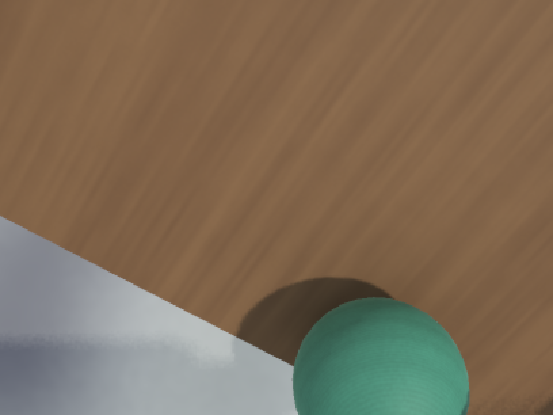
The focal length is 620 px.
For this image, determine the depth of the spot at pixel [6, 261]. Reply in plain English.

Roughly 152 millimeters from the viewpoint.

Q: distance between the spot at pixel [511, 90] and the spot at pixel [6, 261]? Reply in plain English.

126 millimeters

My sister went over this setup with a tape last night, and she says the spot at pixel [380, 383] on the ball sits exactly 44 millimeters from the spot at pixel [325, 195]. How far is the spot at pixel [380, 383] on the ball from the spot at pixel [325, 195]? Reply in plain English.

That's given as 44 millimeters.

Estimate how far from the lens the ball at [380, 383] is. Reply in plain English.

127 millimeters.

